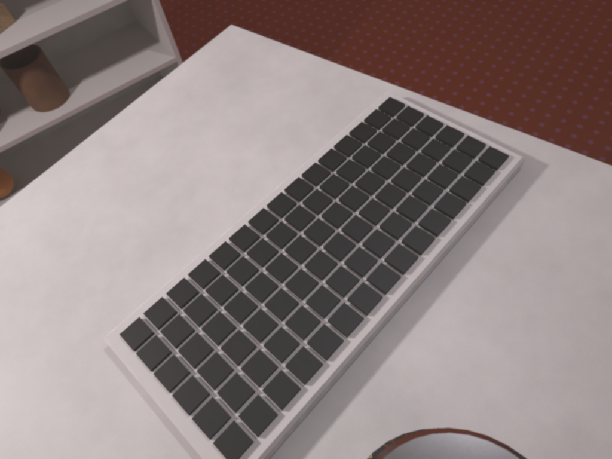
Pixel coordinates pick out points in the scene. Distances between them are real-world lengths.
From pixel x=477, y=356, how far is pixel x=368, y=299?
Around 7.4 centimeters
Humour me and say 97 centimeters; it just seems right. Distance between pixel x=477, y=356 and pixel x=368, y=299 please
Around 7.4 centimeters
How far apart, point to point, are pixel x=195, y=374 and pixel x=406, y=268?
Around 14.8 centimeters
